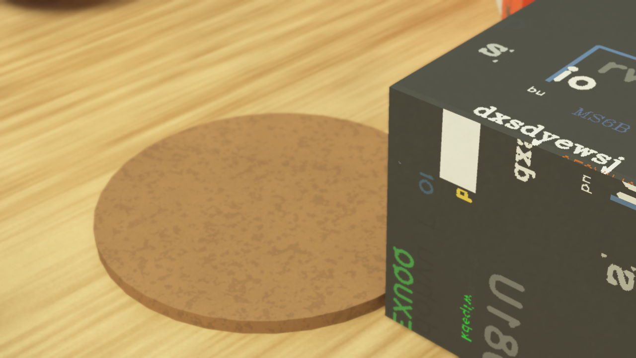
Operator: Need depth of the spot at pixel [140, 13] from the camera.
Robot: approx. 40.3 cm
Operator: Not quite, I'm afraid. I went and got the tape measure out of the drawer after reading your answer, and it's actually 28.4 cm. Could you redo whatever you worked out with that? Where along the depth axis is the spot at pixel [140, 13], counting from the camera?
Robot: 28.4 cm
